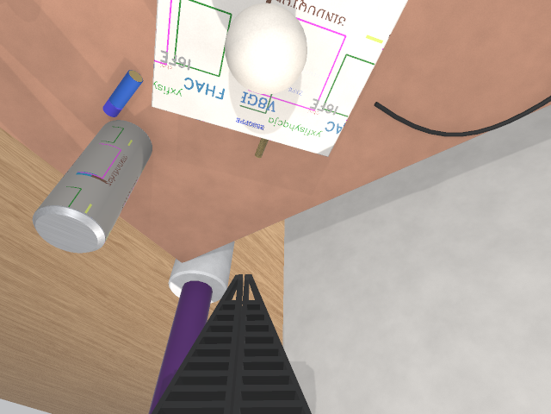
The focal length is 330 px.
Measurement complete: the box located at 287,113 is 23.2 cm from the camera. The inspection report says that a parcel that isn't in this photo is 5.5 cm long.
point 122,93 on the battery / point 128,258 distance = 162.9 cm
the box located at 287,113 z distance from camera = 23.2 cm
